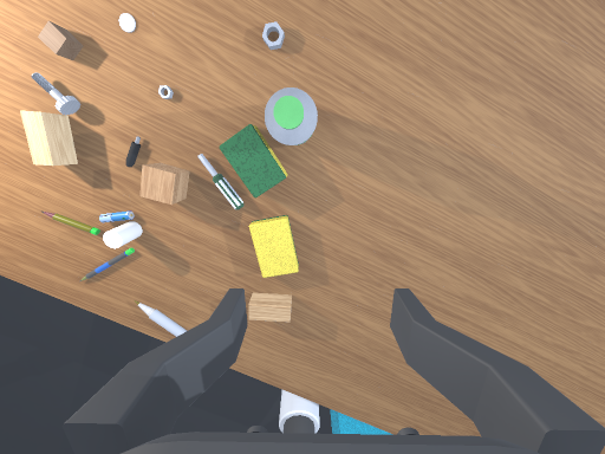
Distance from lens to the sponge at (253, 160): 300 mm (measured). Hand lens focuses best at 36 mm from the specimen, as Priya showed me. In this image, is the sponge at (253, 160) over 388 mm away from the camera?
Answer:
Nope
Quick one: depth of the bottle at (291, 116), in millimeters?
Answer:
208 mm
